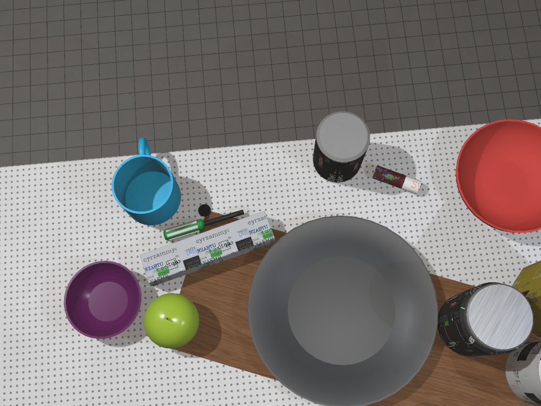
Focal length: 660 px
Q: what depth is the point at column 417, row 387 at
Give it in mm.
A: ~930 mm
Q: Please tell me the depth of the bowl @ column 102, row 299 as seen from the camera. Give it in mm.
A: ~963 mm
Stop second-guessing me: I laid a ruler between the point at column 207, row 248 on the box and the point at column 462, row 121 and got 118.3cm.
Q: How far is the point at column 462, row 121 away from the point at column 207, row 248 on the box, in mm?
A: 1183 mm
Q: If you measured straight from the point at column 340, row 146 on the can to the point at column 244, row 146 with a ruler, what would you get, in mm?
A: ~180 mm
